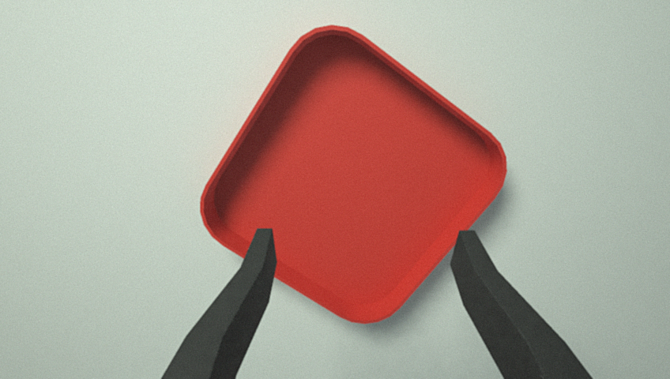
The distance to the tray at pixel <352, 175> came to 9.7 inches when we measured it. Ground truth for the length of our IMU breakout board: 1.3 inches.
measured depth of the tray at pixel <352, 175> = 9.7 inches
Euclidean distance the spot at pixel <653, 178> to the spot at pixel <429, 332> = 7.6 inches
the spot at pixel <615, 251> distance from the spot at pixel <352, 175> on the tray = 8 inches
